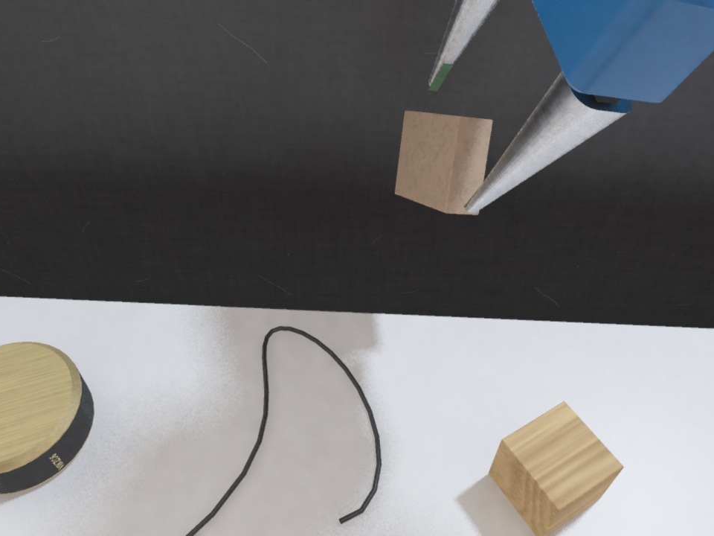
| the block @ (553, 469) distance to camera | 0.351 m |
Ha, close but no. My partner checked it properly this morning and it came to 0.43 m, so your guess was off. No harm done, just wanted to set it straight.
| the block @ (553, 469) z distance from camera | 0.43 m |
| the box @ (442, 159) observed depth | 0.47 m |
